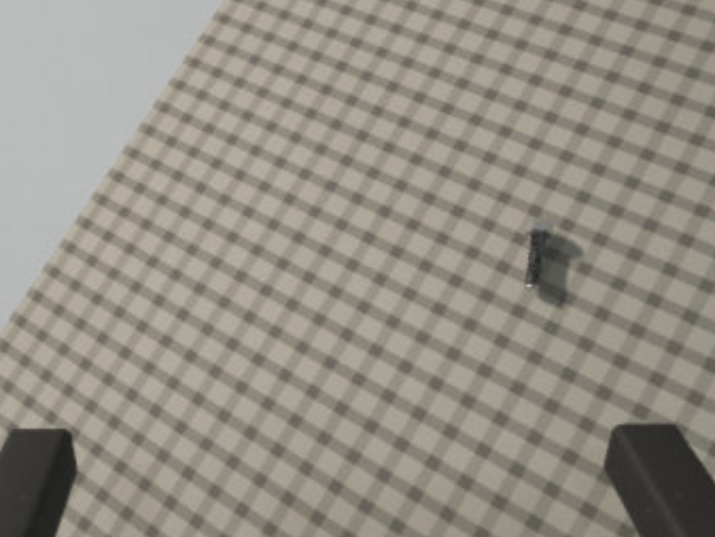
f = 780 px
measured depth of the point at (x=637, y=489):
15.1 cm
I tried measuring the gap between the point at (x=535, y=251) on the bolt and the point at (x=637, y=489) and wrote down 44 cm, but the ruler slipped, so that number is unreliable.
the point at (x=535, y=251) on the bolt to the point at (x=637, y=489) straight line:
7.9 cm
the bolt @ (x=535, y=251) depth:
21.5 cm
